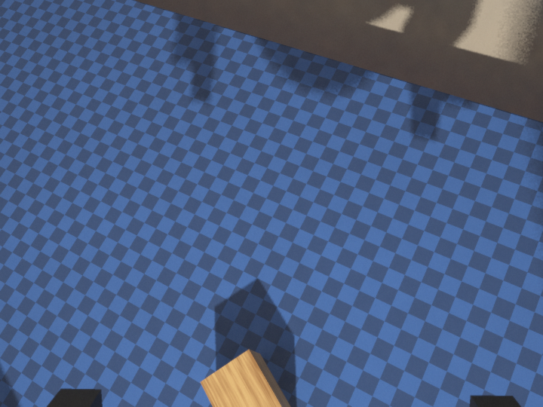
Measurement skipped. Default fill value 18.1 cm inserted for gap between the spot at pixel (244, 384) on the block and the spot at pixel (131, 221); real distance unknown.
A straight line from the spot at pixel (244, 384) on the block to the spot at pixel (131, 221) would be 11.6 cm long.
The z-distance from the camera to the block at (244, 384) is 20.5 cm.
